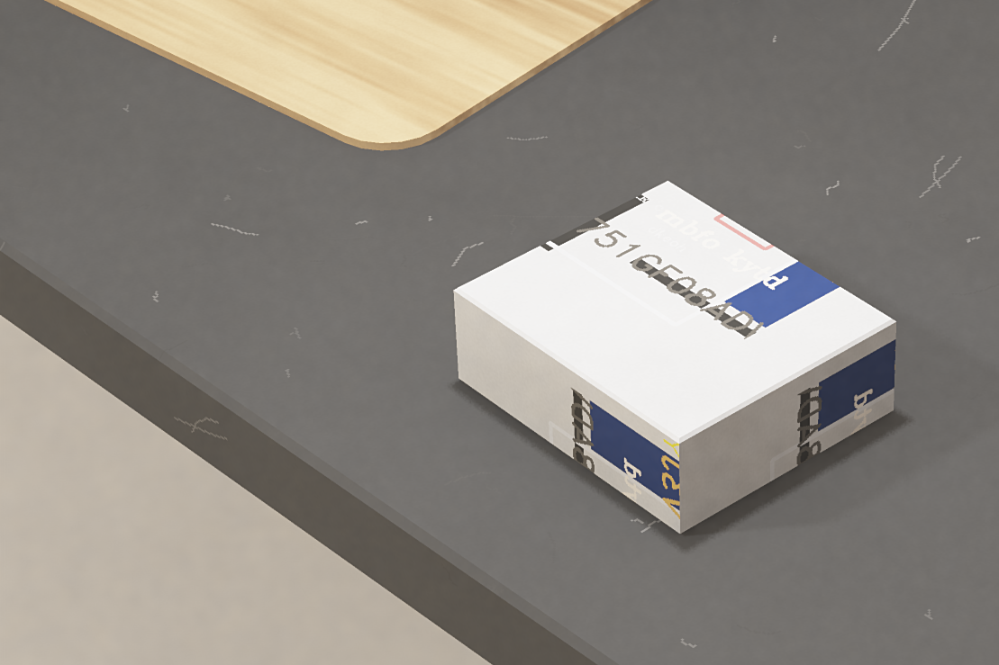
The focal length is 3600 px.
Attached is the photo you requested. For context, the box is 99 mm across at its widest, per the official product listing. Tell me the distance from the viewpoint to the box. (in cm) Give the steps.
Physical size ≈ 9.9 cm (your figure)
Edges: (534, 249), (822, 451)
Size in pixels = √((822 - 534)² + (451 - 249)²) = 352 px
Depth = focal length · physical size / size in pixels = 3600 · 9.9 / 352 = 101.2 cm
